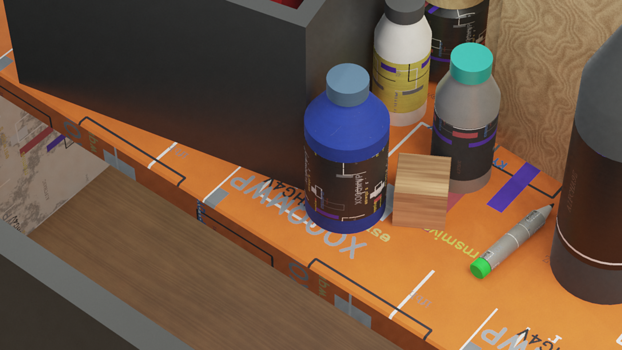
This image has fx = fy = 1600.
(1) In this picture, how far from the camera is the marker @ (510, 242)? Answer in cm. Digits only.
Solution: 117
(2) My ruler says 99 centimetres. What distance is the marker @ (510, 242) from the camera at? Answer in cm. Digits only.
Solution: 99
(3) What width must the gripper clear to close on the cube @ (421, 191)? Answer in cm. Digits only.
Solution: 3
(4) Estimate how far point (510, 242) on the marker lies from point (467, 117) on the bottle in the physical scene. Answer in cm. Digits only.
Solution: 8
